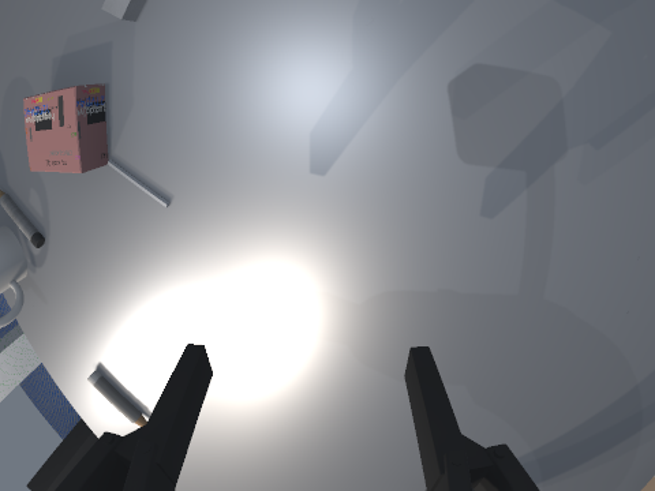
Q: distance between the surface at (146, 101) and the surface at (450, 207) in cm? 18.6
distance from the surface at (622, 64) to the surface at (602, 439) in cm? 32.8
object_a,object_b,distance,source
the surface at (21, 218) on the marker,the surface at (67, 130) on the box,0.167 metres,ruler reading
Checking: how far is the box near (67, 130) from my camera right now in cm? 17.4
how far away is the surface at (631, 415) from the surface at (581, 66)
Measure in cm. 33.5
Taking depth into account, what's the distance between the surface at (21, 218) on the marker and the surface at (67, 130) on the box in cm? 16.7
